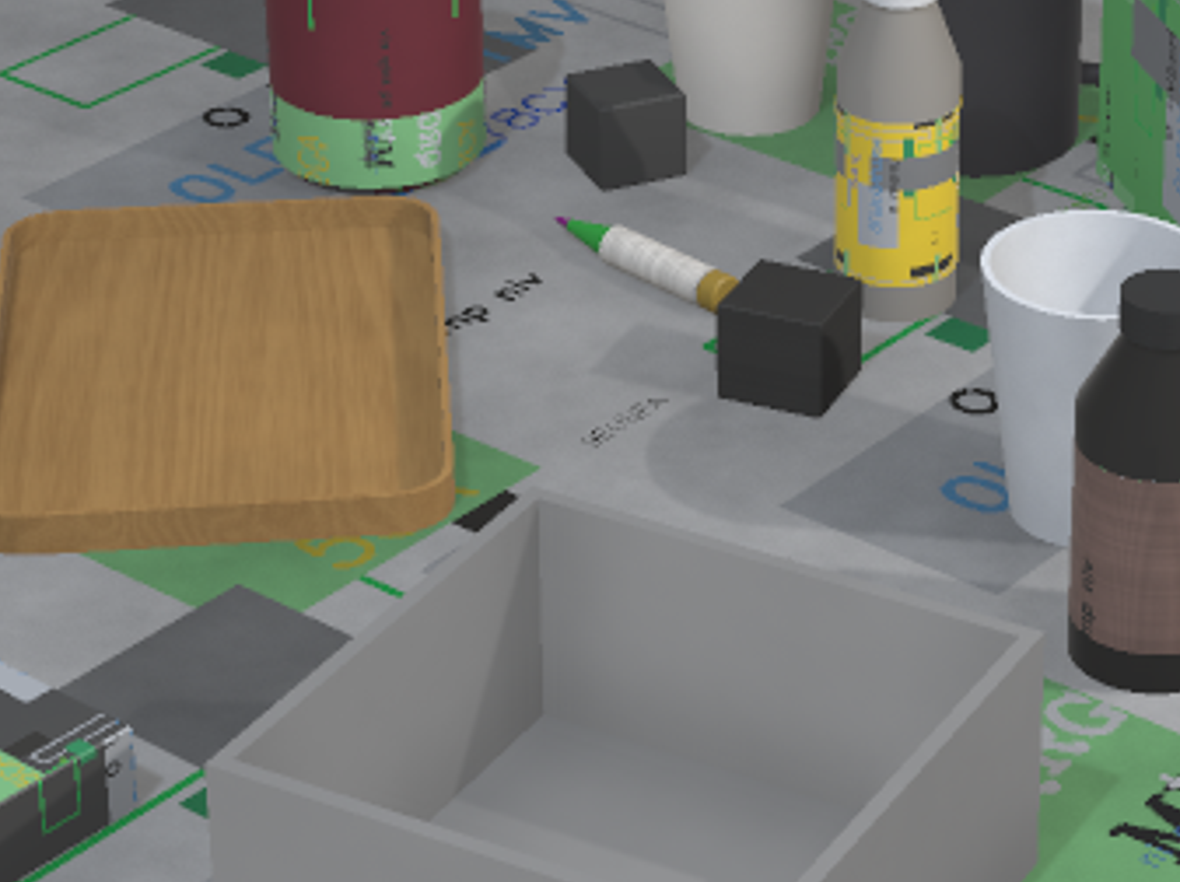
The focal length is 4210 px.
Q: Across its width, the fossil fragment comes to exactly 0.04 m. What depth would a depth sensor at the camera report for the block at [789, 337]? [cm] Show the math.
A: Physical span: about 5.3 cm
Opposite edges: (718, 324), (859, 352)
Apparent span = sqrt((859 - 718)^2 + (352 - 324)^2) = 144 px
Depth = focal length * physical span / apparent span = 4210 * 5.3 / 144 = 155.0 cm
